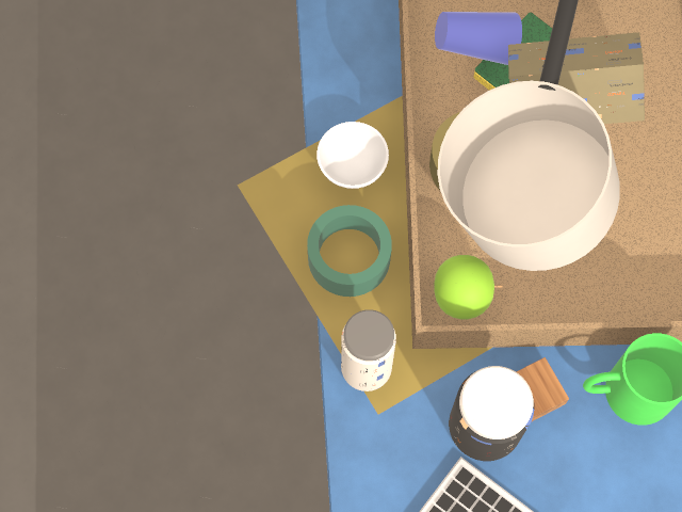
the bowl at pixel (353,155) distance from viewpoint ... 1.77 m.
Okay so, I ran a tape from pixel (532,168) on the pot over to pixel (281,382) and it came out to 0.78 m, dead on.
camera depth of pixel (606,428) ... 1.6 m.
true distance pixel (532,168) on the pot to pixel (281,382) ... 0.78 m.
